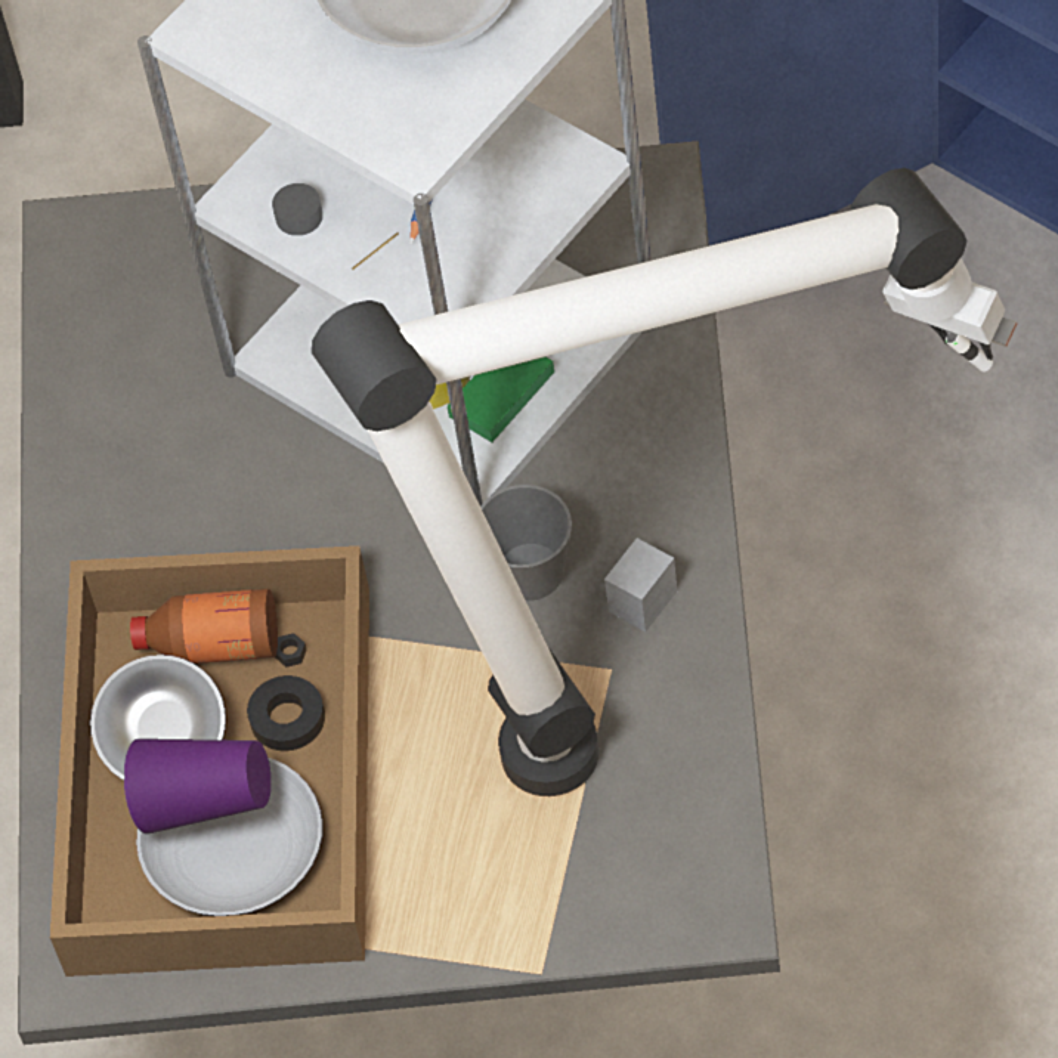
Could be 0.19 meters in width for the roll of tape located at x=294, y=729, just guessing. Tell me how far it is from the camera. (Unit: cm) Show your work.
True span ~ 6.9 cm
Opposite edges: (247, 712), (324, 712)
Span in pixels = 324 - 247 = 77 px
Focal length ~ 4160 px
Depth = focal length * true span / span in pixels = 4160 * 6.9 / 77 = 372.8 cm
